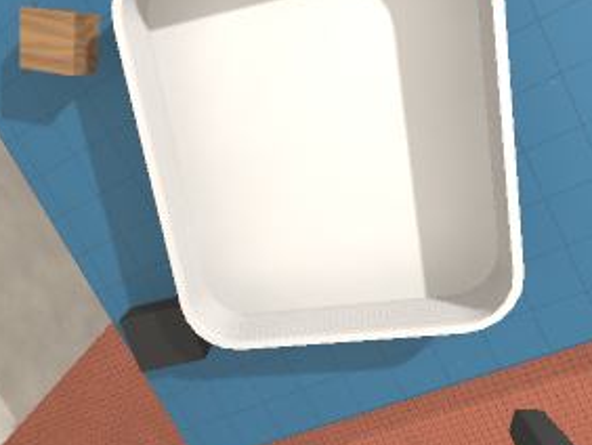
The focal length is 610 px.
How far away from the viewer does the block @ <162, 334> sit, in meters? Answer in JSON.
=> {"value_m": 0.347}
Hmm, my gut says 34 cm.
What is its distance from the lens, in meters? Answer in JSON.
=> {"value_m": 0.347}
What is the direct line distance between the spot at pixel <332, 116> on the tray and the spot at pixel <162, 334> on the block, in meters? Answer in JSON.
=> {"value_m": 0.156}
